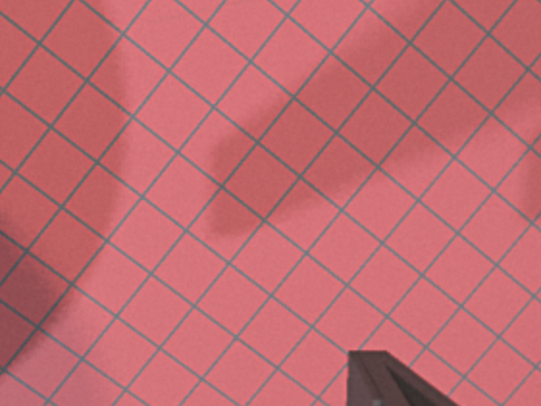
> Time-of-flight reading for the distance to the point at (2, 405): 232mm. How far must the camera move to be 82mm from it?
150mm.
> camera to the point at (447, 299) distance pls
249mm.
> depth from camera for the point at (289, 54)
229mm.
